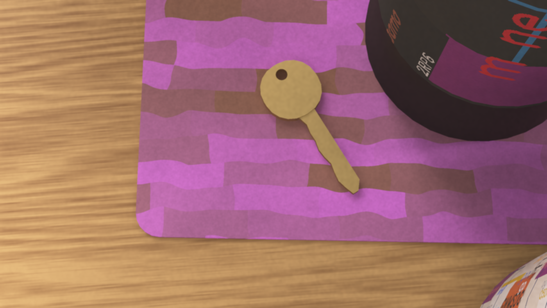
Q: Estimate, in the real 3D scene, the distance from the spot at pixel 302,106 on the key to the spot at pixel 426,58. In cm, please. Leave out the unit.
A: 6.2
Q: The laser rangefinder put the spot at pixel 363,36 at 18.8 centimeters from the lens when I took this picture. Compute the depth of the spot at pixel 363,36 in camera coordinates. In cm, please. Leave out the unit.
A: 18.8
